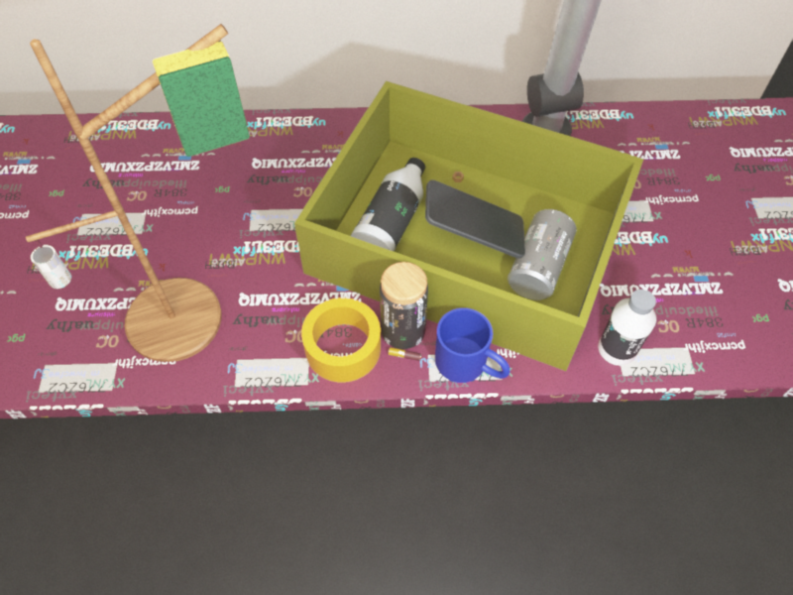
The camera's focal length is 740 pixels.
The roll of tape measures 0.102 metres across.
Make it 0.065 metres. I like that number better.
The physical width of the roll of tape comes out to 0.102 metres.
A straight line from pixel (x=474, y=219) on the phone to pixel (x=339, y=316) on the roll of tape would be 0.228 metres long.
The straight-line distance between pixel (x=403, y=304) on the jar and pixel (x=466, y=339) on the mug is 0.142 metres.
